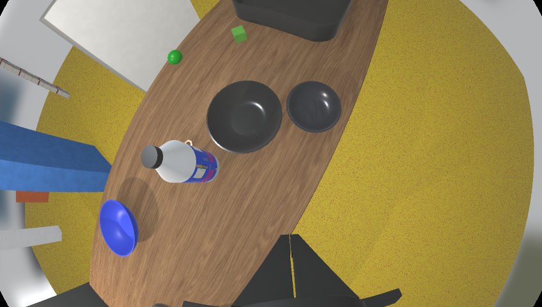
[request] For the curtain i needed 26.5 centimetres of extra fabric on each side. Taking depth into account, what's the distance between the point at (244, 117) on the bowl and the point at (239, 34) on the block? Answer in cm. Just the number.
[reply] 22.5
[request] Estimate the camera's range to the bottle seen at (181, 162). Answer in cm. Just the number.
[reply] 25
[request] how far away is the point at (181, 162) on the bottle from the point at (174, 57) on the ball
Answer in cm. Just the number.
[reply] 33.5
